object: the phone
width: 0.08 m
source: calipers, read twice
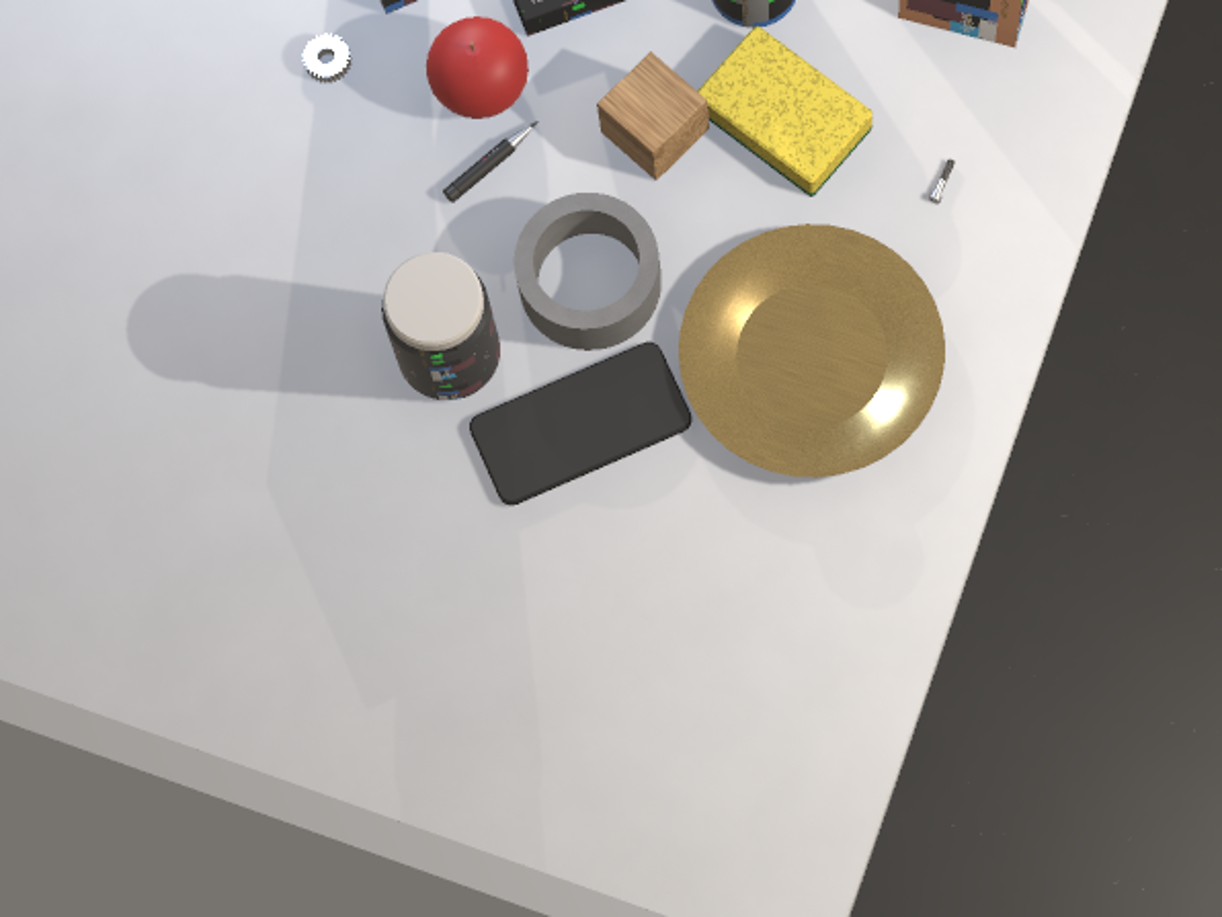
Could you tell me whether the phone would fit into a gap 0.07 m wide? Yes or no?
no
